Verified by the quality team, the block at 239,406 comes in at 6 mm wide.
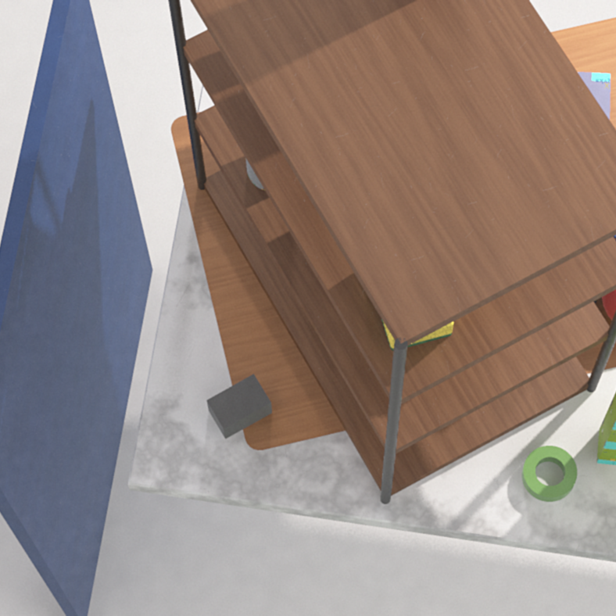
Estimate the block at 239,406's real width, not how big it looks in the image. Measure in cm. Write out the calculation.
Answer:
6 mm can't be right, so I'll go by the picture.
Distance from the camera ≈ 218.9 cm
Edge pixels: (214, 420), (264, 392)
Apparent span = sqrt((264 - 214)^2 + (420 - 392)^2) = 57 px
Focal length ≈ 2030 px
Physical span = distance from the camera * apparent span / focal length = 218.9 * 57 / 2030 = 6.1 cm
